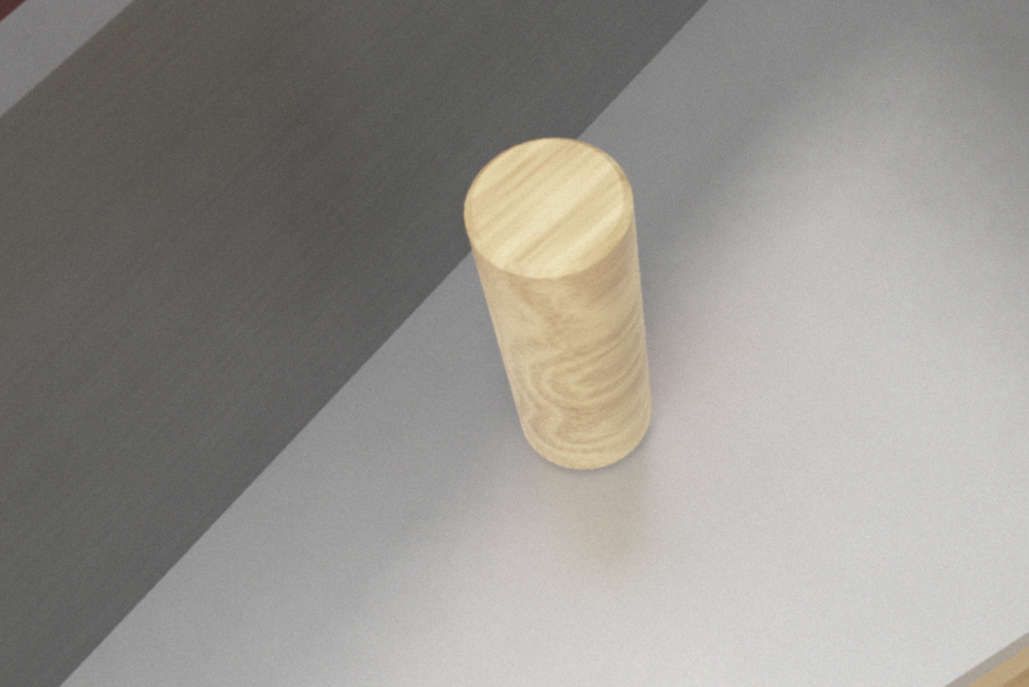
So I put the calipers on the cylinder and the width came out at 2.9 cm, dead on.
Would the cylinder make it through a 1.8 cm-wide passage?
No
